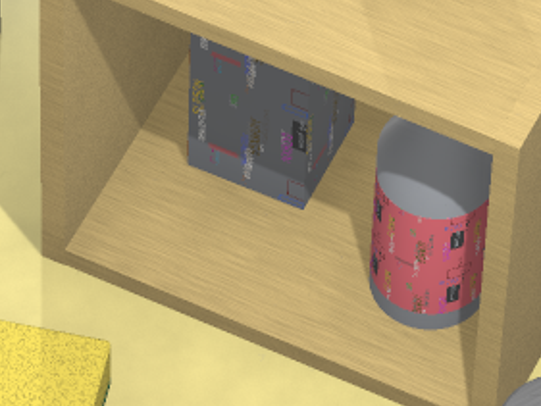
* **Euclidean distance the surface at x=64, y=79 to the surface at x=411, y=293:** 23 cm
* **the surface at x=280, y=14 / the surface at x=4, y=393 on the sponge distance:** 28 cm
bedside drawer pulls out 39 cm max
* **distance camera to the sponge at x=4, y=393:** 337 cm
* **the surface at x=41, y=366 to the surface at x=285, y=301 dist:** 15 cm
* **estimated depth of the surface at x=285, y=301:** 344 cm
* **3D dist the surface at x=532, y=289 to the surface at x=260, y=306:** 17 cm
